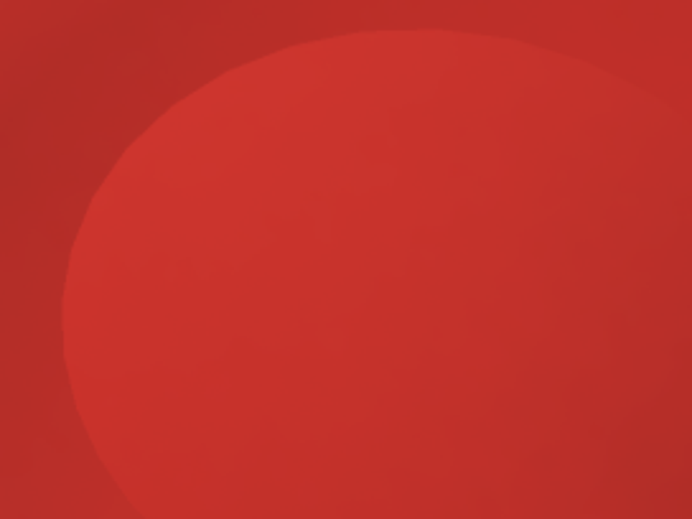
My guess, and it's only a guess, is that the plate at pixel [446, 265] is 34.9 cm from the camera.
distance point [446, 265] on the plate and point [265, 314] About 3.6 cm.
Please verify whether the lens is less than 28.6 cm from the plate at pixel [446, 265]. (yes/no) Yes.
